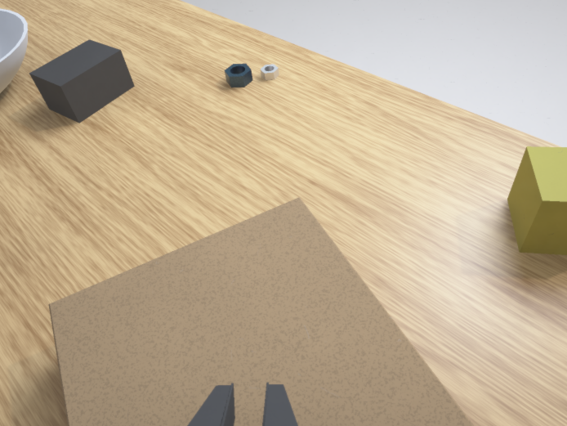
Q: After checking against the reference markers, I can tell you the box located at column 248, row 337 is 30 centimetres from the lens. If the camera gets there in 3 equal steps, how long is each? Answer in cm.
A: 10 centimetres
